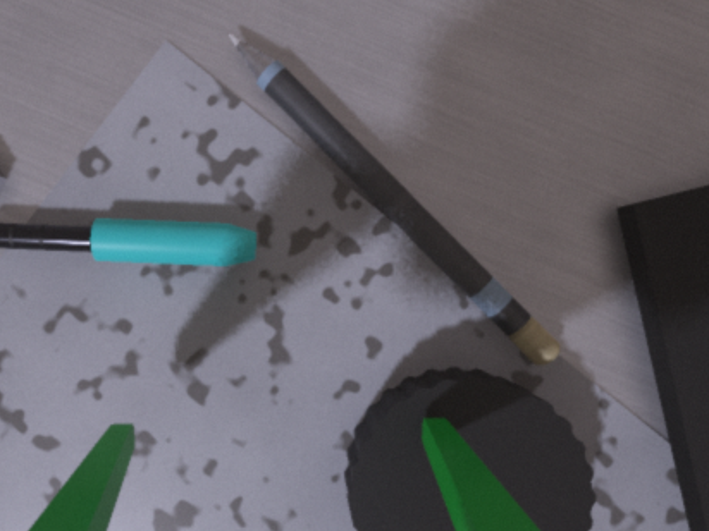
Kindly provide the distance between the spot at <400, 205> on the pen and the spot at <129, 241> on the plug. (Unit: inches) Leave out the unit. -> 2.6
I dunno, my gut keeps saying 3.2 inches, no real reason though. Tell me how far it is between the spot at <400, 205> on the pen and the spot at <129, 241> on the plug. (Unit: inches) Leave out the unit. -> 2.6
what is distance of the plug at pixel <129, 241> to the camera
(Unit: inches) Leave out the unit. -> 6.2
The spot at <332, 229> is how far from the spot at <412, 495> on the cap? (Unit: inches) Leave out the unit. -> 2.6
